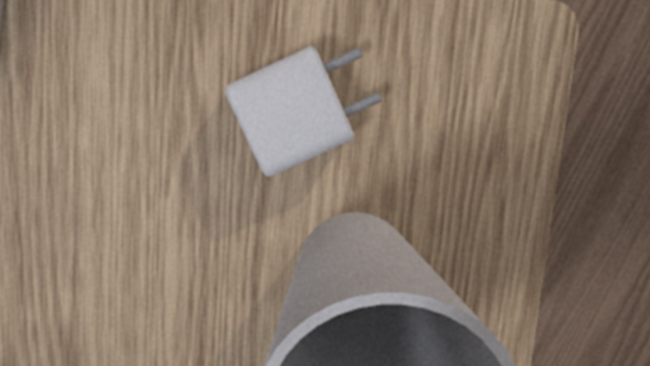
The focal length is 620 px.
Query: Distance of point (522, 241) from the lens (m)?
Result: 0.272m.
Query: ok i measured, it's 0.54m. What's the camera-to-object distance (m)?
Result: 0.54m.
